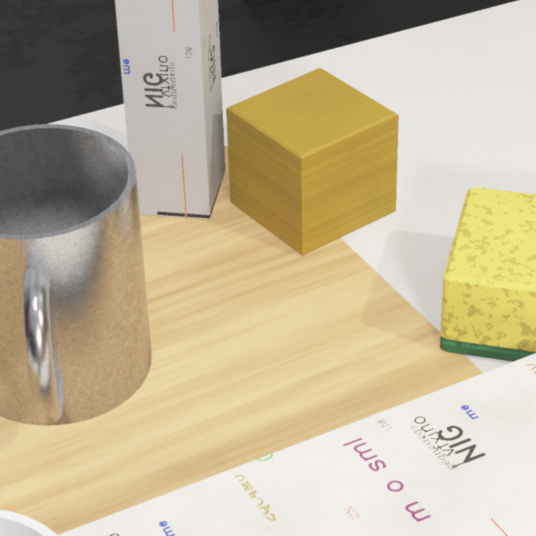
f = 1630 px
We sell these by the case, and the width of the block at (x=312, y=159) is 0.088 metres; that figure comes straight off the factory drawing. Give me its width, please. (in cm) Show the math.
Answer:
Actual span ≈ 8.8 cm (your figure)
So the width is 8.8 cm.
